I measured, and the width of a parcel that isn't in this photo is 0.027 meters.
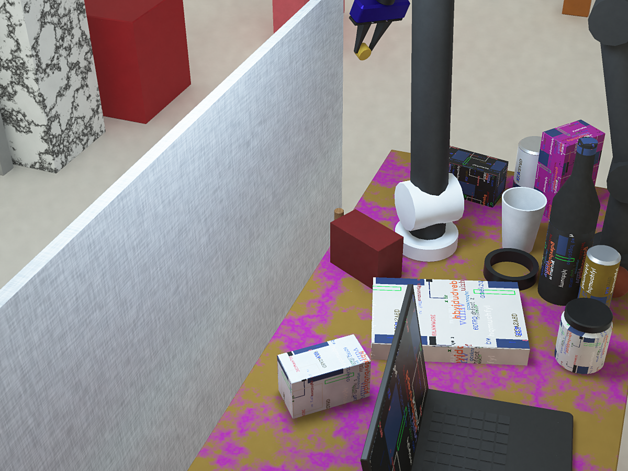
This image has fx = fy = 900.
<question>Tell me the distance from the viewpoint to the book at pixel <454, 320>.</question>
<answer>approx. 1.462 meters</answer>
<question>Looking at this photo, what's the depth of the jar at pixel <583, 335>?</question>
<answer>approx. 1.358 meters</answer>
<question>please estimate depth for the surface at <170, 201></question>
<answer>approx. 1.306 meters</answer>
